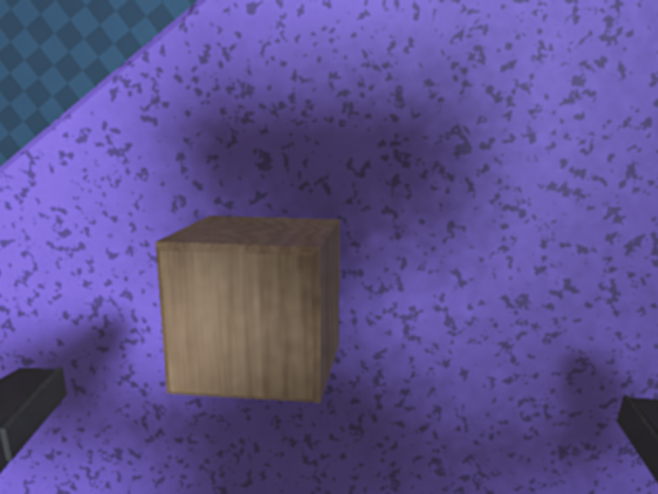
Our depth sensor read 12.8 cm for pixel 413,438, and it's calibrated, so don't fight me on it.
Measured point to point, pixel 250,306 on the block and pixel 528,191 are 6.2 cm apart.
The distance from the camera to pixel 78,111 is 12.2 cm.
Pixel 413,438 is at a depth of 12.8 cm.
